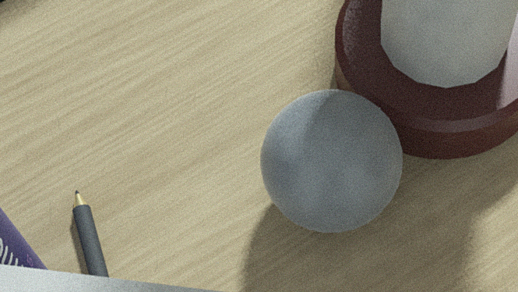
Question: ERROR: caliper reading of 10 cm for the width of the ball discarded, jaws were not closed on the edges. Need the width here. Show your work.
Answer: Depth: about 42.2 cm
Edge pixels: (260, 161), (402, 161)
Size in the image = 402 - 260 = 142 px
Focal length: about 930 px
True size = depth * size in the image / focal length = 42.2 * 142 / 930 = 6.4 cm
